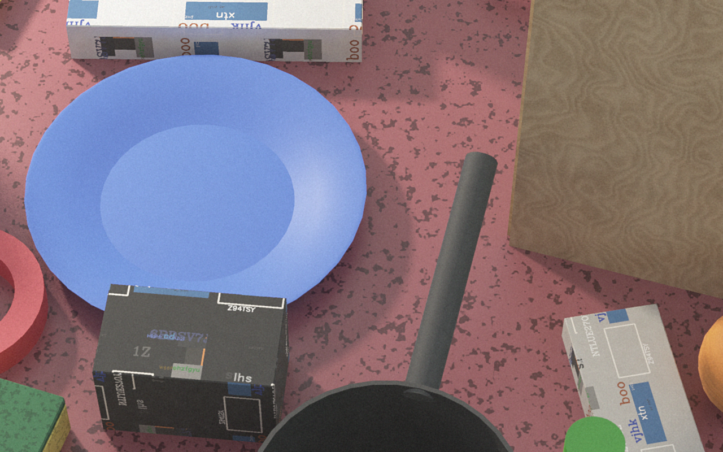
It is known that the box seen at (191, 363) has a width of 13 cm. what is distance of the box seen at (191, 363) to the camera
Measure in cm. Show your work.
True size = 13.0 cm (your figure)
Edge pixels: (95, 355), (287, 371)
Size in the image = √((287 − 95)² + (371 − 355)²) = 193 px
Focal length ≈ 2070 px
Distance = focal length × true size ÷ size in the image = 2070 × 13.0 ÷ 193 = 139.4 cm
